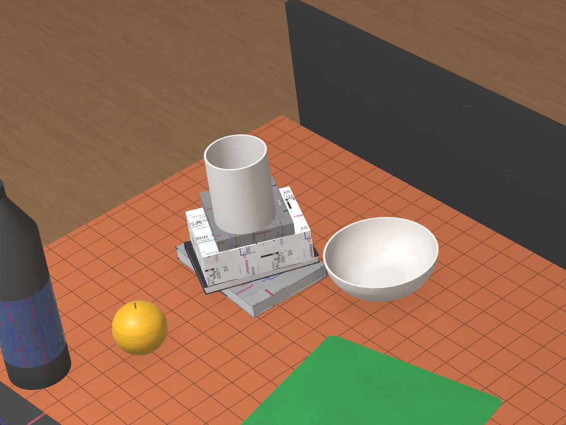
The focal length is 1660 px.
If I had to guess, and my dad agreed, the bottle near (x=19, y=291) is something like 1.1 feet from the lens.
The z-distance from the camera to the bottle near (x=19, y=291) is 7.1 feet.
